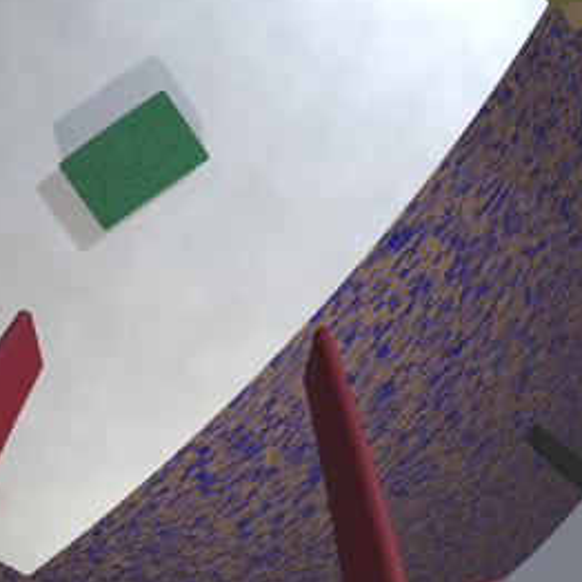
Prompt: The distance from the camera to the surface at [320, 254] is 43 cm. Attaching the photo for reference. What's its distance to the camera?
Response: 43 cm

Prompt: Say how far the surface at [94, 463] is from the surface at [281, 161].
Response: 40.2 cm

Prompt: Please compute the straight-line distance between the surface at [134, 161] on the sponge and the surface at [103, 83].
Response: 8.5 cm

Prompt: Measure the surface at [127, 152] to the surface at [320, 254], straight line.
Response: 21.8 cm

